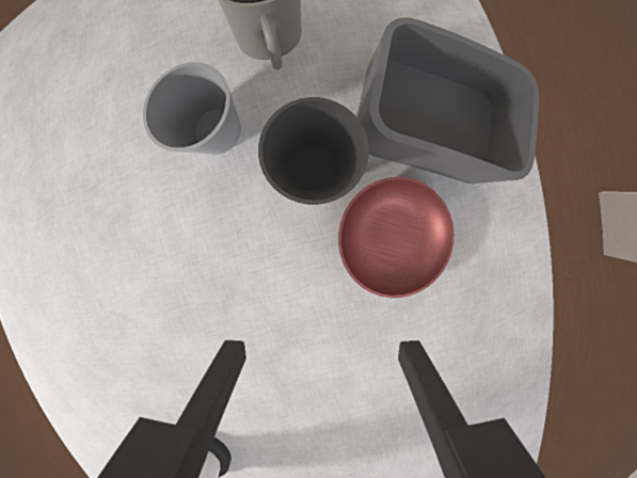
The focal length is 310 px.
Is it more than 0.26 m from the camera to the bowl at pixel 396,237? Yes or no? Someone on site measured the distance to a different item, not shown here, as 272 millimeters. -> yes
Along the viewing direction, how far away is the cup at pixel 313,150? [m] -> 0.311 m
